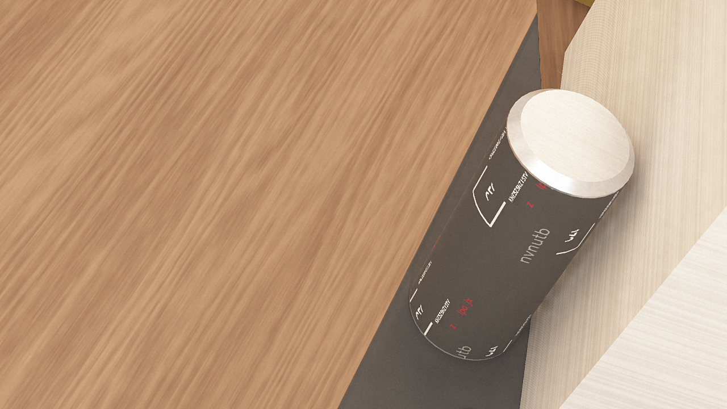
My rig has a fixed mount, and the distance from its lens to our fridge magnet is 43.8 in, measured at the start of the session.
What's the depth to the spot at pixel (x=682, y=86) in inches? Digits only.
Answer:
20.5
